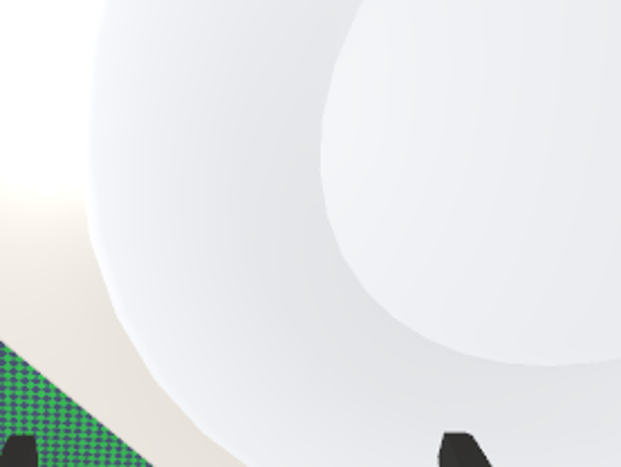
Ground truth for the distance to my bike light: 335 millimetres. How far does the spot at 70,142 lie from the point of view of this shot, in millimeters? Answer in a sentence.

That's 179 millimetres.

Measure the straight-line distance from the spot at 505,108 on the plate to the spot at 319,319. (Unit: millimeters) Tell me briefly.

Around 65 millimetres.

